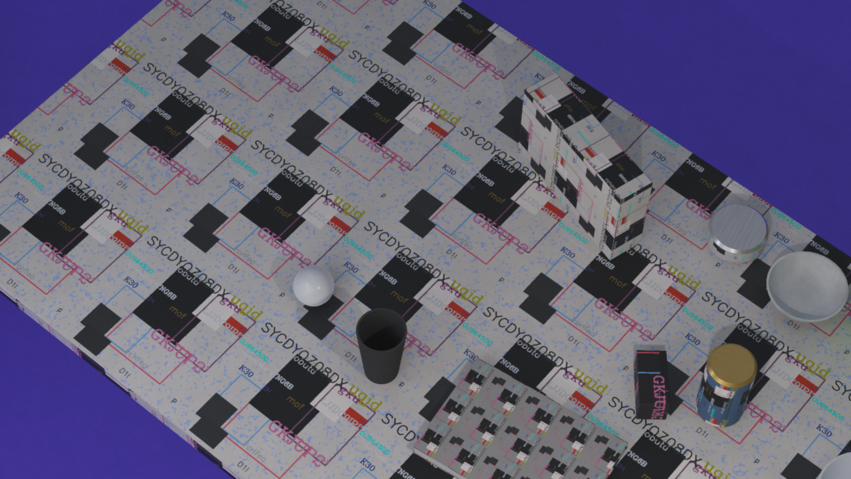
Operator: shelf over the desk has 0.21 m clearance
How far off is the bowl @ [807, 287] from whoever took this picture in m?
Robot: ~2.84 m
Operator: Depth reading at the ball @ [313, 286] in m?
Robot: ~2.77 m
